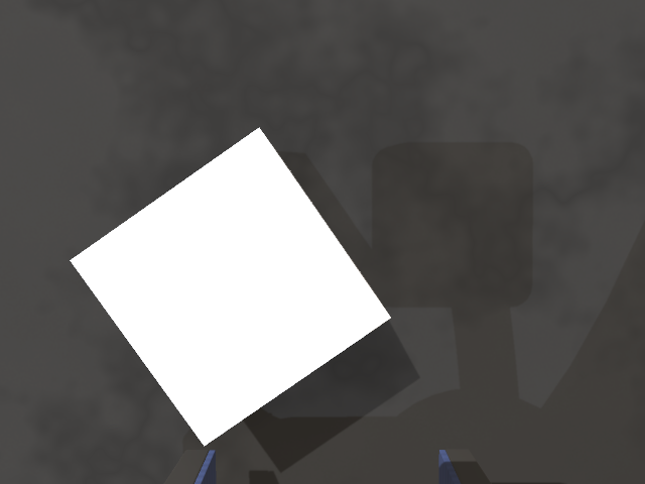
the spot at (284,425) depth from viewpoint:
18 cm
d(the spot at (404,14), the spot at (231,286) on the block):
10.1 cm
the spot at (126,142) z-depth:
17.5 cm
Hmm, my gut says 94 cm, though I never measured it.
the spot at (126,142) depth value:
17.5 cm
